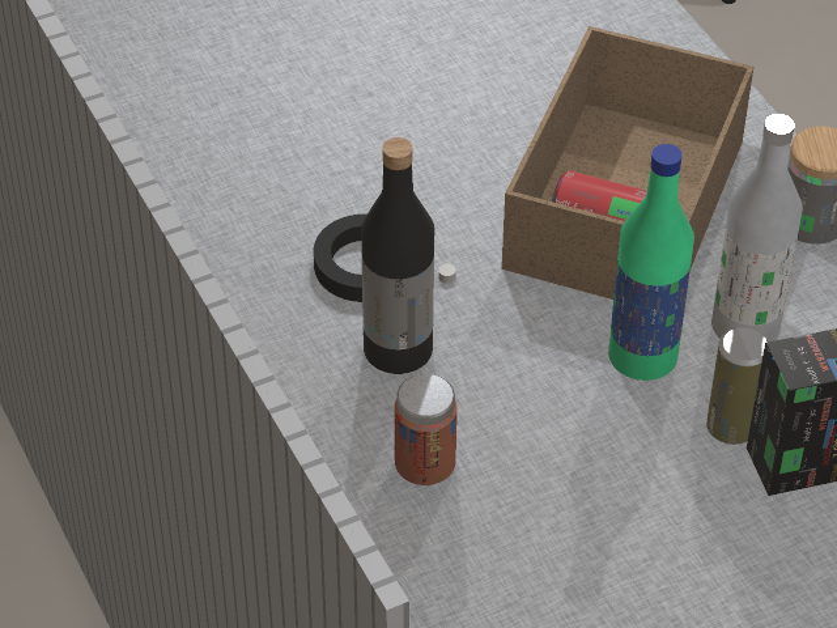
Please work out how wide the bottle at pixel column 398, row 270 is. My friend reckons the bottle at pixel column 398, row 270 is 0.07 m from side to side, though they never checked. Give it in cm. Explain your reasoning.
Depth ≈ 232.0 cm
Edges: (361, 255), (433, 255)
Size in the image = 433 - 361 = 72 px
Focal length ≈ 2240 px
True size = depth * size in the image / focal length = 232.0 * 72 / 2240 = 7.5 cm
